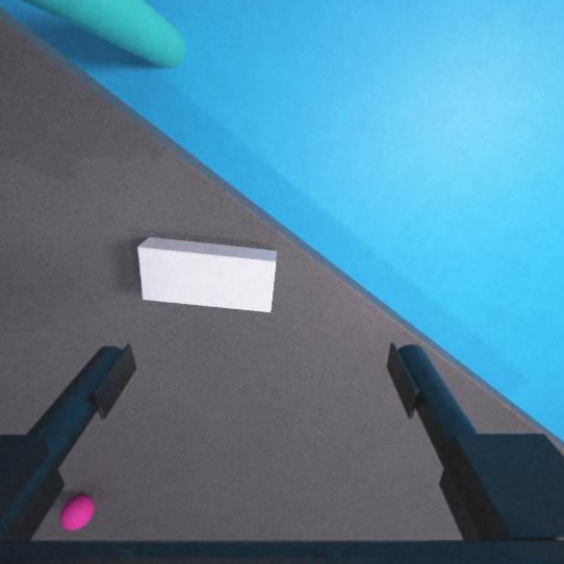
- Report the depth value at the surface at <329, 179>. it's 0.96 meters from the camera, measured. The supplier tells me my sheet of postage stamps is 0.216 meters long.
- 0.96 meters.
